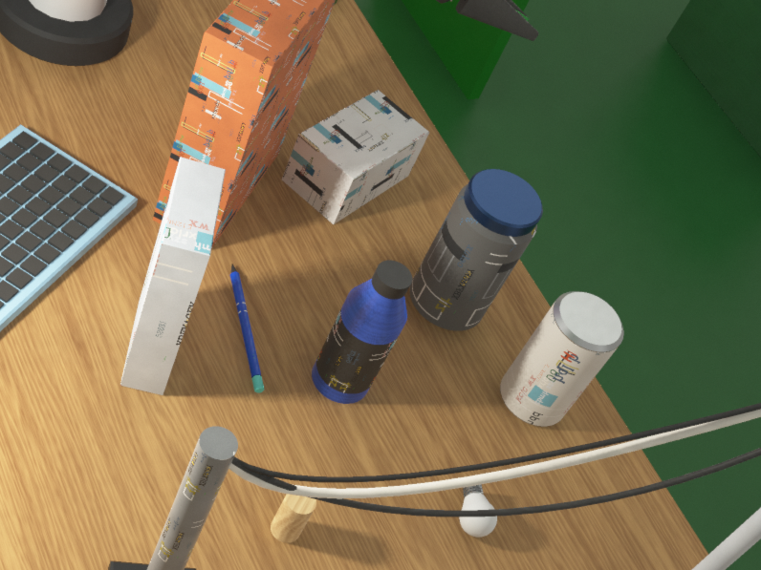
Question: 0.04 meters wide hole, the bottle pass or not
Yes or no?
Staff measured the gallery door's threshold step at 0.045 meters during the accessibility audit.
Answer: no

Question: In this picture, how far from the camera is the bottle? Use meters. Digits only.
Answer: 0.994

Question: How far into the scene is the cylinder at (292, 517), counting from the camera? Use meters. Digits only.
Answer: 0.935

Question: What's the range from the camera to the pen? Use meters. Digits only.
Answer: 1.07

